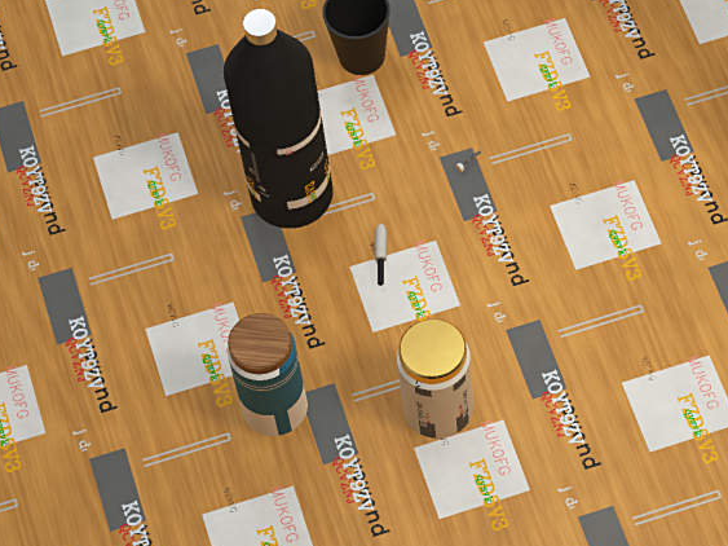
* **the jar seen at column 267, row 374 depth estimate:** 2.37 m.
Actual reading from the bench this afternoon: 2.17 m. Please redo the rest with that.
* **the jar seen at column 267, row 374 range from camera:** 2.17 m.
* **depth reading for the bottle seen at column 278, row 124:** 2.22 m.
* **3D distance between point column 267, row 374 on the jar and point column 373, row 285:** 0.21 m.
